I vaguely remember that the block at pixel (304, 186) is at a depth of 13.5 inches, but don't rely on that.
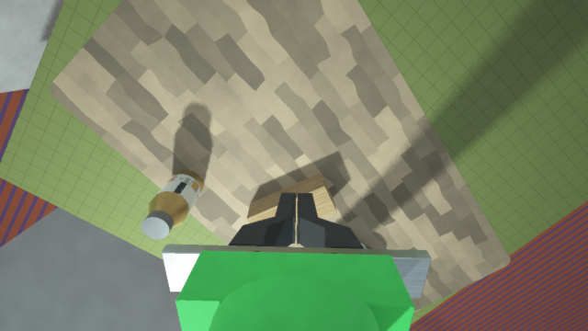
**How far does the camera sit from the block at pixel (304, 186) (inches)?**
14.6 inches.

